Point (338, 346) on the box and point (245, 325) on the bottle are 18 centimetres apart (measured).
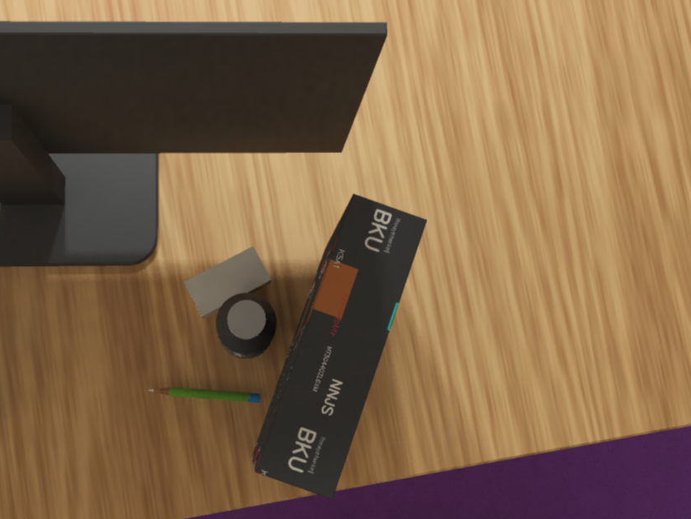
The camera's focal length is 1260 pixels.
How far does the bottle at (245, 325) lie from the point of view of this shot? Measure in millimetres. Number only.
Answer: 1093
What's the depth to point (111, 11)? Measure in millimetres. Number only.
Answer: 1280
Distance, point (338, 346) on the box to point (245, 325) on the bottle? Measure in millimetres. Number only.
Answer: 180
